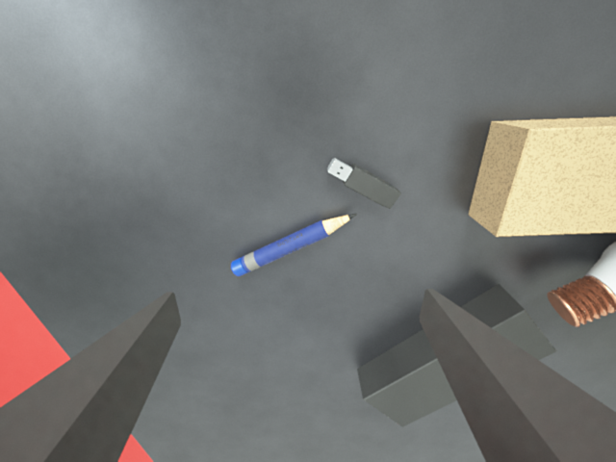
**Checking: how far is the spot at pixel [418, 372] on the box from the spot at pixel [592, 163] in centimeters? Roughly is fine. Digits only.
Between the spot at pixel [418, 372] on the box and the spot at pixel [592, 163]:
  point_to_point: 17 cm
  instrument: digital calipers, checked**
17

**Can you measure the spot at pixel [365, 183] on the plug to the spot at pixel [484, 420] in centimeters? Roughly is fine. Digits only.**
12

